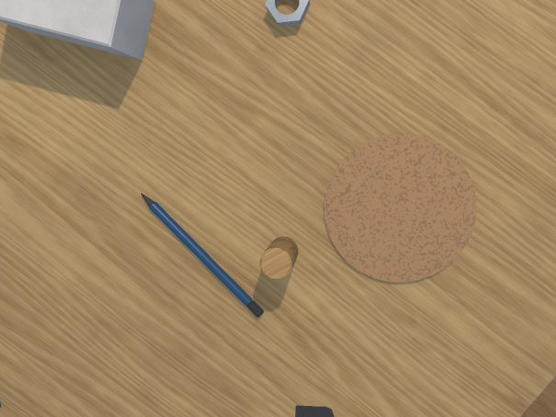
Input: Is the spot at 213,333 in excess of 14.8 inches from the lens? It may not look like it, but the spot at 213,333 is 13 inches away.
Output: nope
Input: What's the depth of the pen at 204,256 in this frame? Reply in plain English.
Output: 12.6 inches.
